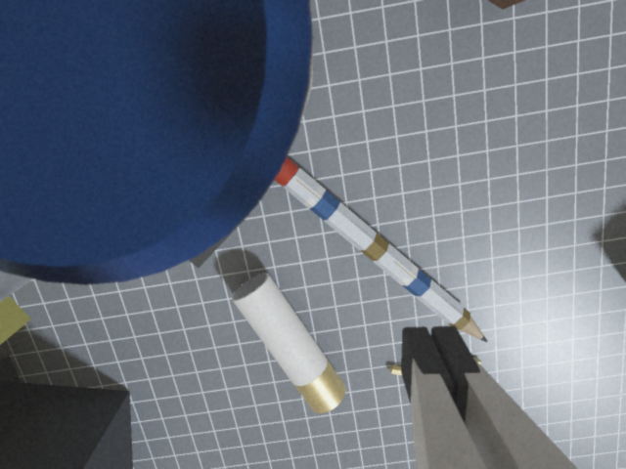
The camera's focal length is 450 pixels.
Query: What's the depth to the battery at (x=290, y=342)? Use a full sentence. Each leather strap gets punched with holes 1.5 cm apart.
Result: The depth at the battery at (x=290, y=342) is 18.3 cm.
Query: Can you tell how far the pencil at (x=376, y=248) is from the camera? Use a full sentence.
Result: The pencil at (x=376, y=248) has a depth from the camera of 17.9 cm.
